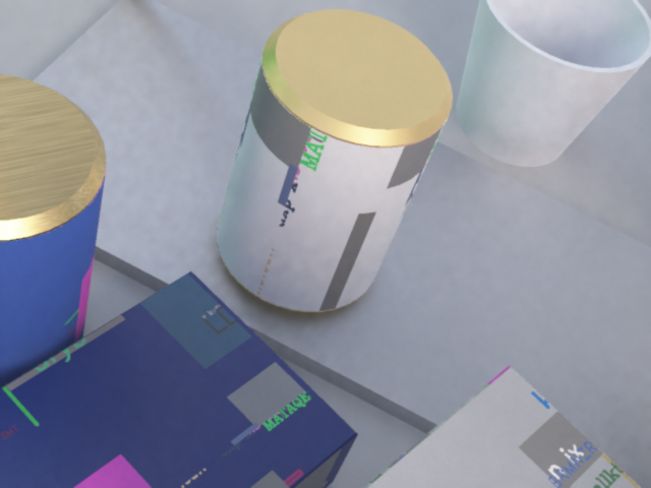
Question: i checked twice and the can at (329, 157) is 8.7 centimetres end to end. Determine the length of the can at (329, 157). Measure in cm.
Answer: 8.7

